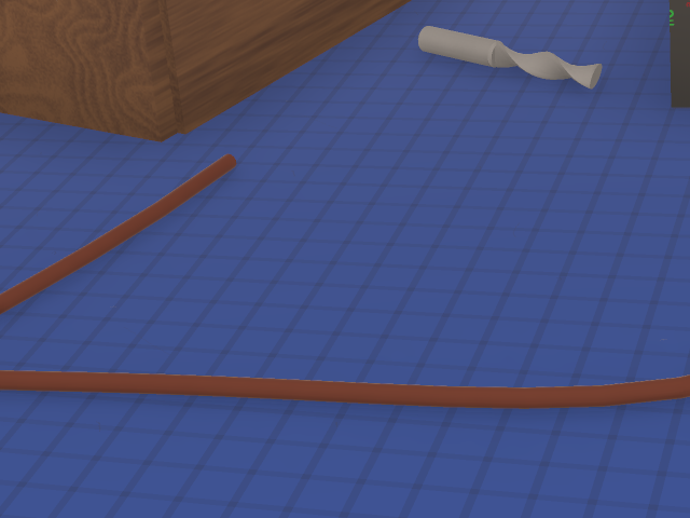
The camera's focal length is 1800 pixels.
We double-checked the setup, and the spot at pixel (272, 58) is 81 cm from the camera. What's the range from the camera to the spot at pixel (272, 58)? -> 81 cm
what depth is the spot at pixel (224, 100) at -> 79 cm
